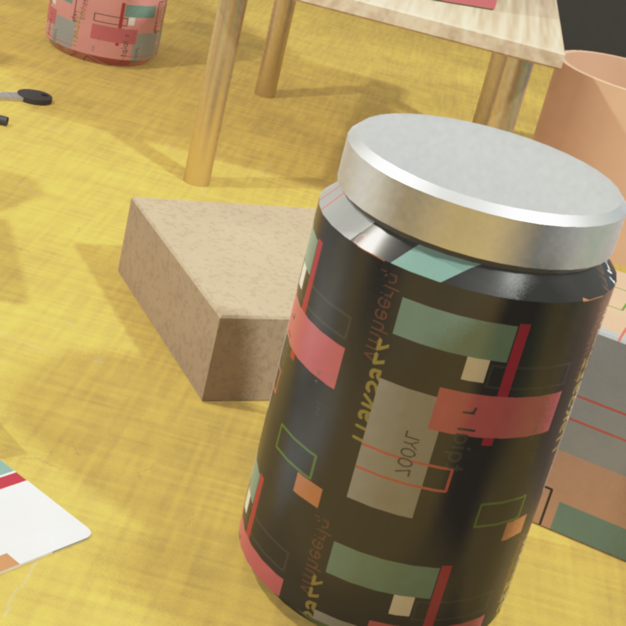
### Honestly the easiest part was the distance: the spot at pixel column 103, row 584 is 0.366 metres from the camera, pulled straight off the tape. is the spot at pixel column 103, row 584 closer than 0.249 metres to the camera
nope

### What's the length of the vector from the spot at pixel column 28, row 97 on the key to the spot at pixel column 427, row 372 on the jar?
0.466 metres

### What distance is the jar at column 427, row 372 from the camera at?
0.329 metres

